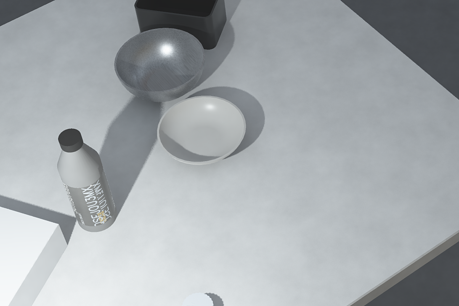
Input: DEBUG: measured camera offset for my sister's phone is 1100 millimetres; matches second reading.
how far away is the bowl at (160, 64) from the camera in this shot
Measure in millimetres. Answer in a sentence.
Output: The depth is 1478 millimetres.
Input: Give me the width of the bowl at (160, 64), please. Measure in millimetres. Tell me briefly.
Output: 142 millimetres wide.
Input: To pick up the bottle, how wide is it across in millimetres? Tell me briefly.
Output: 57 millimetres, roughly.
